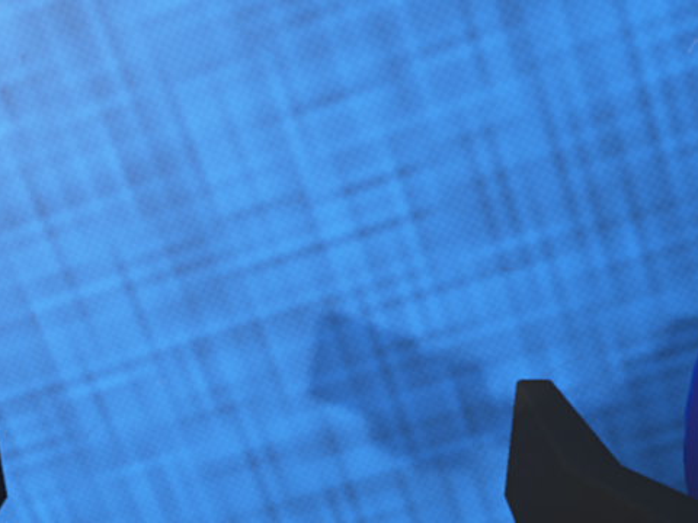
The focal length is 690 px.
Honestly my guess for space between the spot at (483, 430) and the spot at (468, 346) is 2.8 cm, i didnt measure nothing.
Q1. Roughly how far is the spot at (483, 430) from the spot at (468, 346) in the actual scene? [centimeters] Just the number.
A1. 2.4

